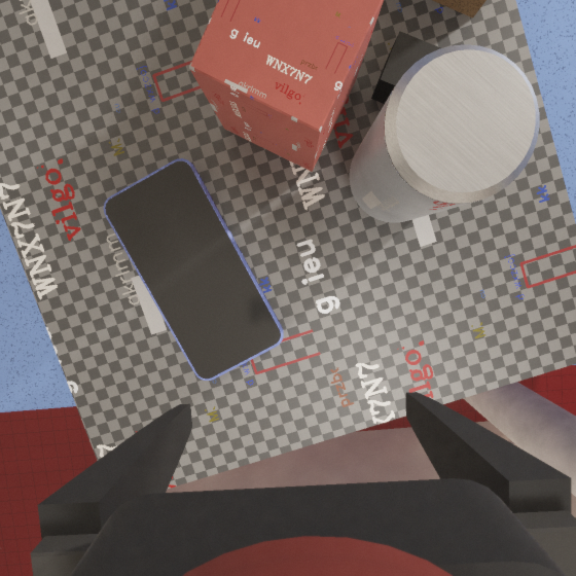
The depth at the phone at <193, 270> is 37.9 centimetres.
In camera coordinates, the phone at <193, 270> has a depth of 37.9 centimetres.
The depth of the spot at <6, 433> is 133.9 centimetres.
